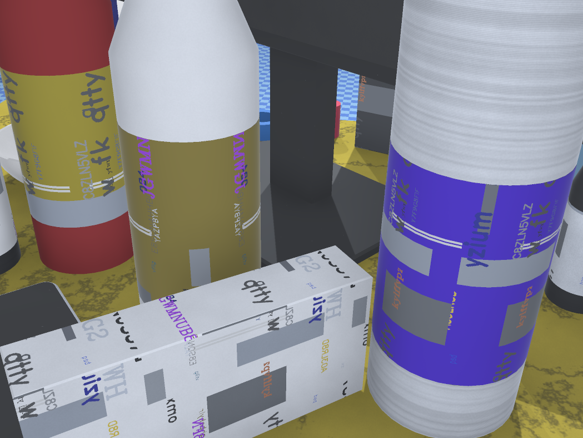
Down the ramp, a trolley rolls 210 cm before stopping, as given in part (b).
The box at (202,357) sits 30 cm from the camera.
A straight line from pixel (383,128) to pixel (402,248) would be 38 cm long.
